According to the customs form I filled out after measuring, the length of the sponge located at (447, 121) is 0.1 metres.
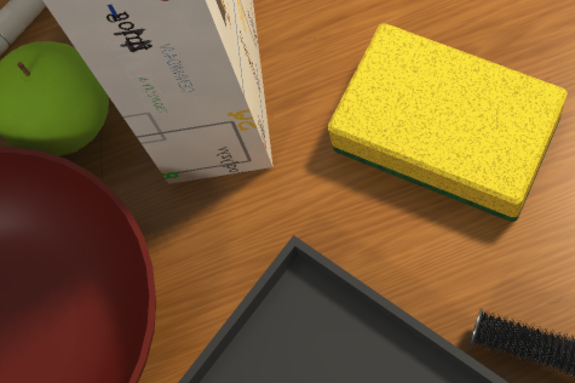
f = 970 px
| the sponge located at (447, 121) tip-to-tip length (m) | 0.1 |
